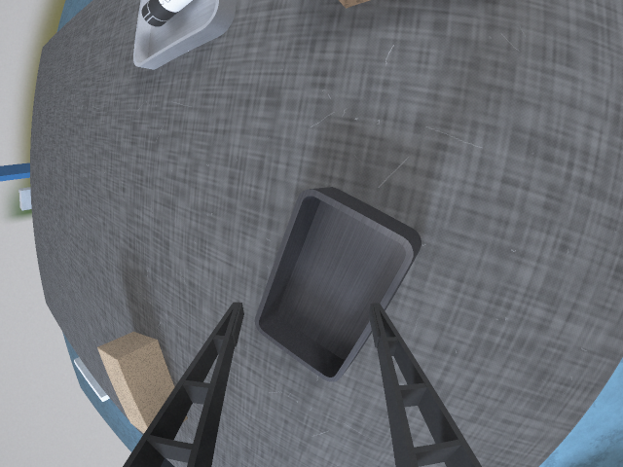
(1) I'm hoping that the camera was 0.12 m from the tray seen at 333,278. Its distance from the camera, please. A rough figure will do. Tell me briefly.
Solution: Measured from the camera, the tray seen at 333,278 is 0.21 m away.
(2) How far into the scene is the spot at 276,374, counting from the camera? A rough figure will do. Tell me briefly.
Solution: The spot at 276,374 sits 0.26 m from the camera.
